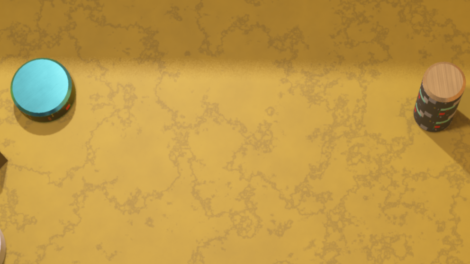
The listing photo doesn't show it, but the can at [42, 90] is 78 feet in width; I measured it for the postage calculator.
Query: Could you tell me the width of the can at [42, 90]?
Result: I think there's been a mix-up: it looks like 0.3 feet, not 78 feet.
